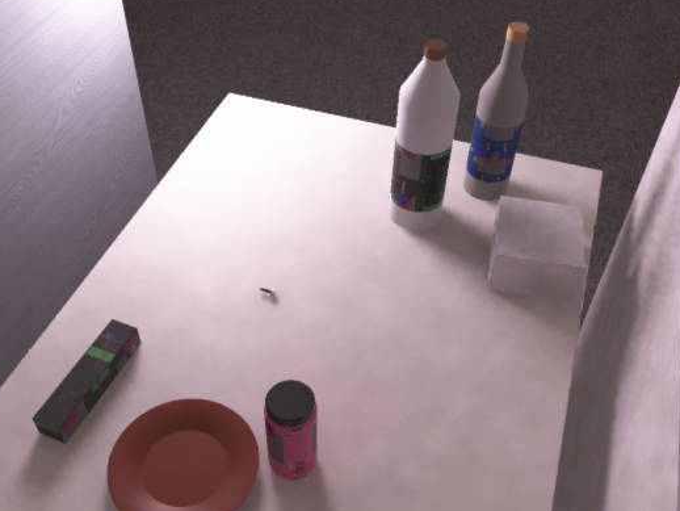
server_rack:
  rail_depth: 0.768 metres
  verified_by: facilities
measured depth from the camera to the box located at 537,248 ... 1.107 metres
